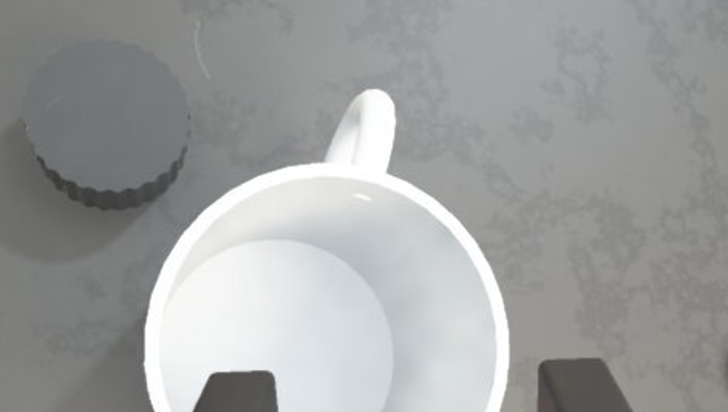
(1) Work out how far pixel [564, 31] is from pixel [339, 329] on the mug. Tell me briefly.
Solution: Around 0.161 m.
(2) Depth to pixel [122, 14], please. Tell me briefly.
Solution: 0.298 m, roughly.
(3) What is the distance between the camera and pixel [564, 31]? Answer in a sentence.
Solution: Pixel [564, 31] sits about 0.346 m away.
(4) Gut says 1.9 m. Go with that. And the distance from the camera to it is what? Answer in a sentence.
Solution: It's roughly 0.346 m from the lens.
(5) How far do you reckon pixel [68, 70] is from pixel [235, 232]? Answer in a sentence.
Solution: They're about 0.073 m apart.
